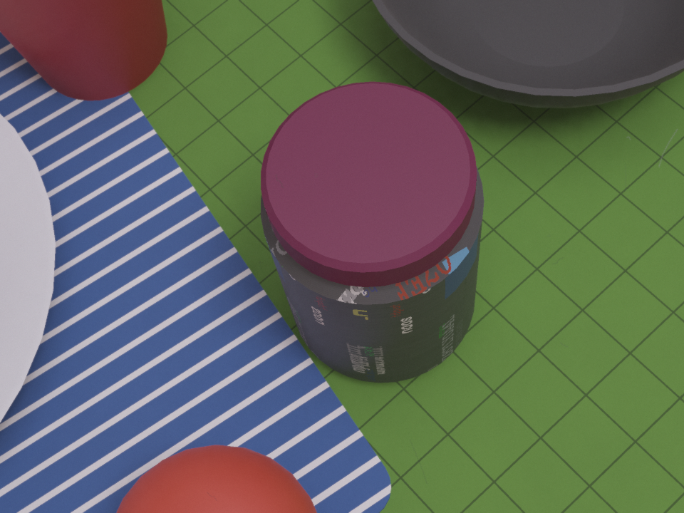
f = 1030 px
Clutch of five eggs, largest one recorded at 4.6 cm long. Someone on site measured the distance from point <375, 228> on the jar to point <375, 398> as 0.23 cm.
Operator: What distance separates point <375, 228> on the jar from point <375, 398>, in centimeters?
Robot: That 0.23 cm doesn't fit this picture. I'd estimate 10.7 cm.
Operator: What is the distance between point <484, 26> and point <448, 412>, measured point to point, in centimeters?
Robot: It's about 17 cm.
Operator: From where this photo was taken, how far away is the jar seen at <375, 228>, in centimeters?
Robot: It's roughly 29.8 cm from the lens.
